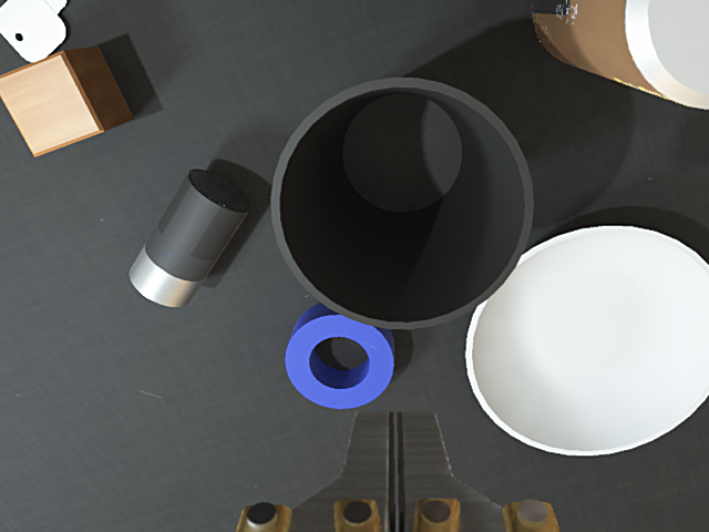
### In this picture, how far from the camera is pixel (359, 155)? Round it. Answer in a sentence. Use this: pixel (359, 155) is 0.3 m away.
You said it's 0.3 m.

